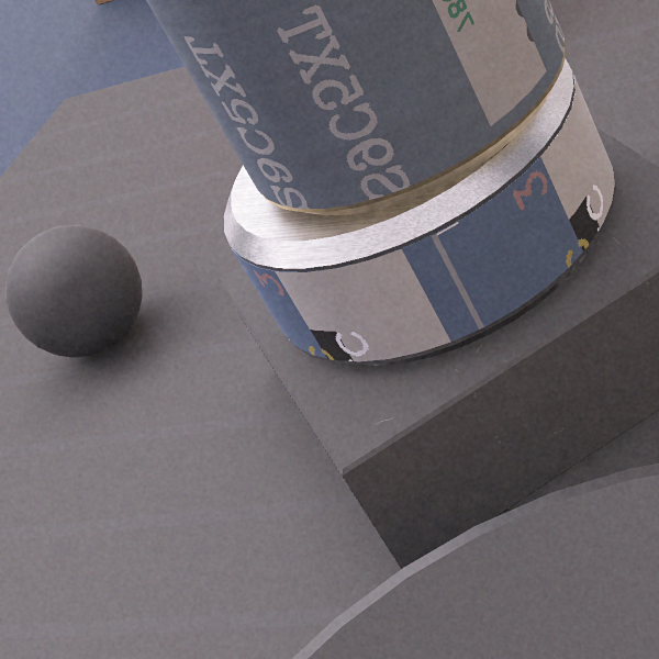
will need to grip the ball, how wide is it 3.9 cm
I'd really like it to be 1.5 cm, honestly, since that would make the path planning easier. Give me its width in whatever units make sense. 3.9 cm
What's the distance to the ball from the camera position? 41.5 cm
